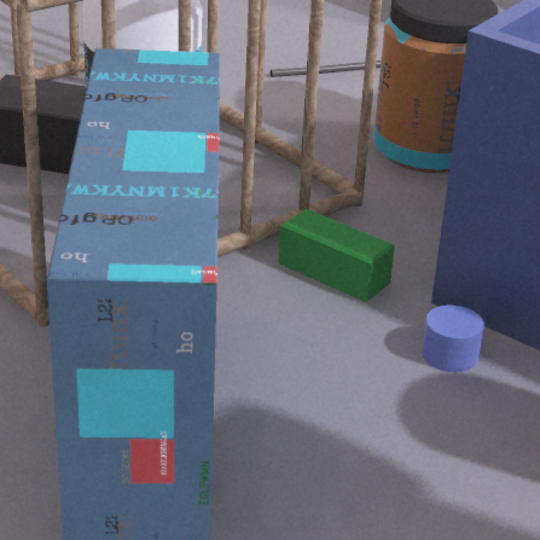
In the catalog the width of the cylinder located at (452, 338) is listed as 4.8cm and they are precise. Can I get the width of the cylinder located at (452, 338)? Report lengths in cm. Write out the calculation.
True span ≈ 4.8 cm (from the question)
There's nothing to calculate: the width is 4.8 cm.
